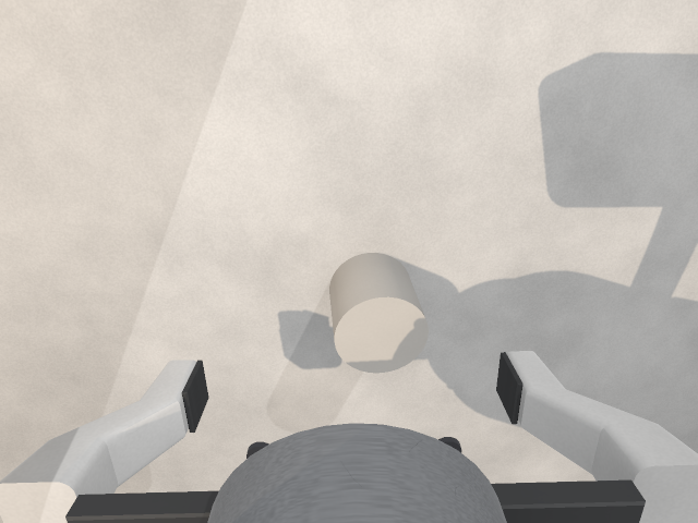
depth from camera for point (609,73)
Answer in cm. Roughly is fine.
Its depth is about 16 cm.
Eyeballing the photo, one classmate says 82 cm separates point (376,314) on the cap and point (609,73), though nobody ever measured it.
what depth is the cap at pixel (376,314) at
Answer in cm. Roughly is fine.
It's 16 cm away.
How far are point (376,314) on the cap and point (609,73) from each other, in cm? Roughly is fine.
I'd say 11 cm.
